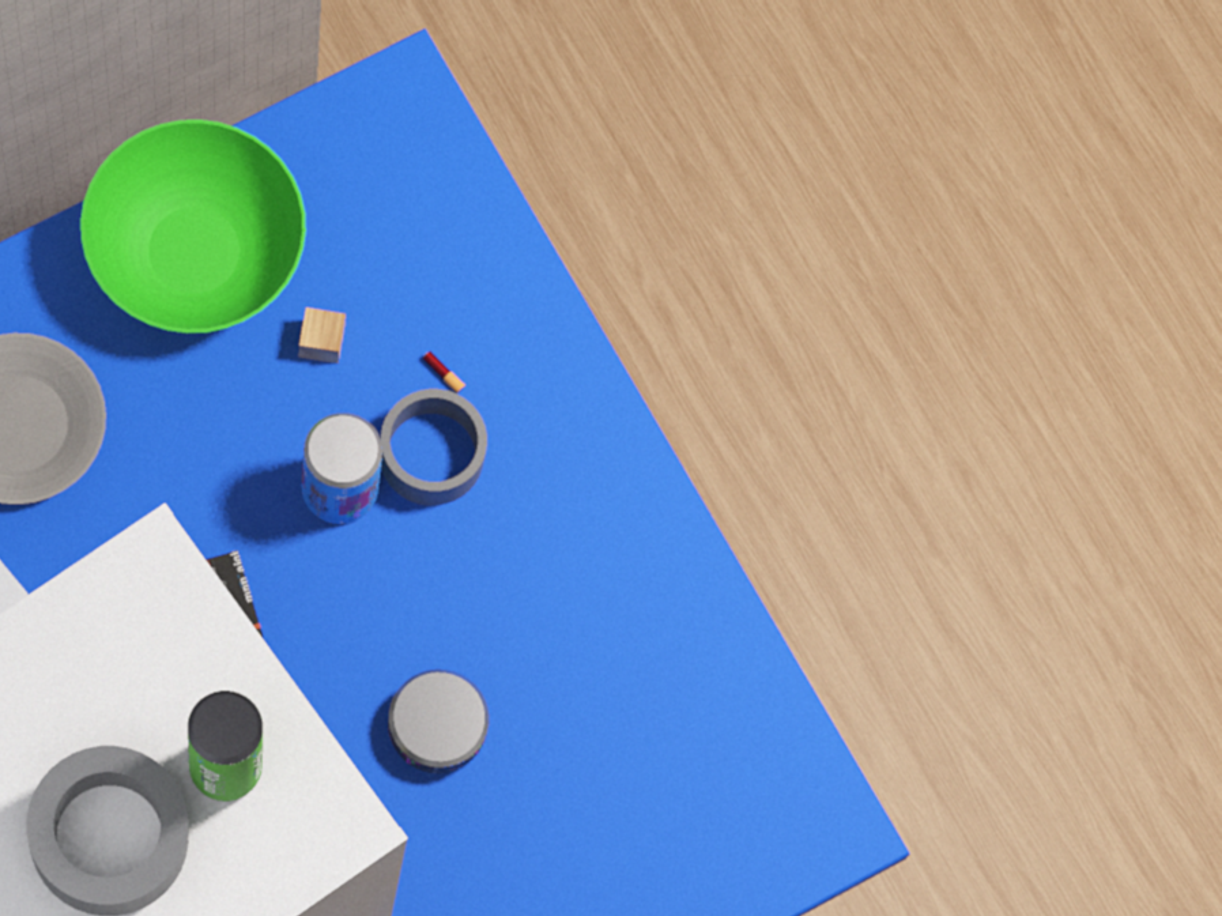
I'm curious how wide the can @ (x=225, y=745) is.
0.05 metres.
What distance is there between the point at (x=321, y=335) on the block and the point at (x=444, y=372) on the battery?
0.11 metres.
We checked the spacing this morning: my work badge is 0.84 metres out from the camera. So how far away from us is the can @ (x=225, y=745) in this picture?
2.89 metres.
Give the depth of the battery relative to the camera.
3.66 metres.
